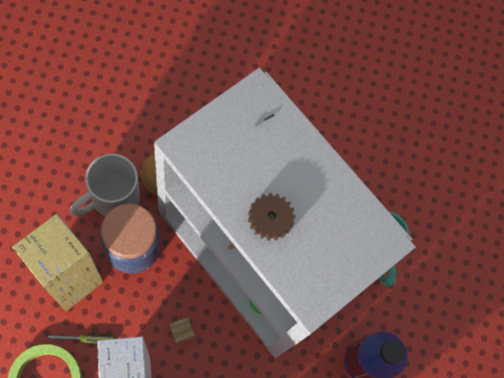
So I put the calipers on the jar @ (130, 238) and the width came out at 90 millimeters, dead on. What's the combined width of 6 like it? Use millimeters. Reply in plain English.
That comes to 540 millimeters.
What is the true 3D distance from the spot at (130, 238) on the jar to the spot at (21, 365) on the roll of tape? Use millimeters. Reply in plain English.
The vector from the spot at (130, 238) on the jar to the spot at (21, 365) on the roll of tape has a length of 262 millimeters.
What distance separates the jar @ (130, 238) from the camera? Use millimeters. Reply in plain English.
The jar @ (130, 238) has a depth from the camera of 1125 millimeters.
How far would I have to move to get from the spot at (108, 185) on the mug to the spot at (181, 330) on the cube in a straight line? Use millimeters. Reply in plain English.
Between the spot at (108, 185) on the mug and the spot at (181, 330) on the cube, the distance is 280 millimeters.
